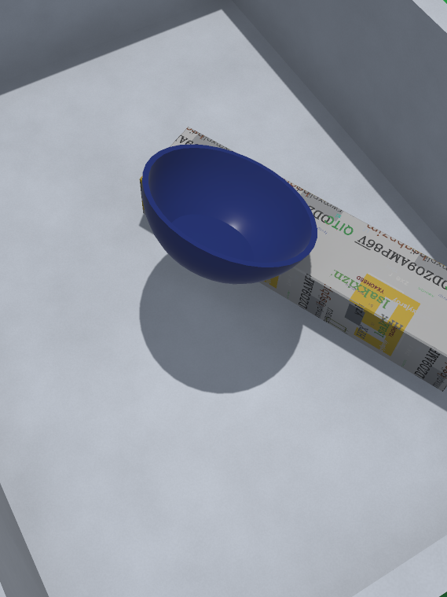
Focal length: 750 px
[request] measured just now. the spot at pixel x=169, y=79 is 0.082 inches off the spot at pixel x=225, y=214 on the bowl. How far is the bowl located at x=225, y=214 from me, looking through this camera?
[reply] 15.5 inches.
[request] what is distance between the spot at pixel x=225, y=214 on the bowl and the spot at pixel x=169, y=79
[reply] Roughly 5.7 inches. The 0.082 inches figure must have the wrong number or unit.
